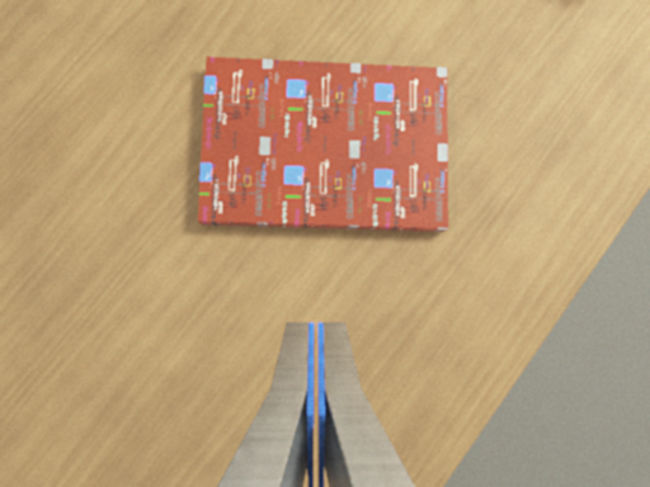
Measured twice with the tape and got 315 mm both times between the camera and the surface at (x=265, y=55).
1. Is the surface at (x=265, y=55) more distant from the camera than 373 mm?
No
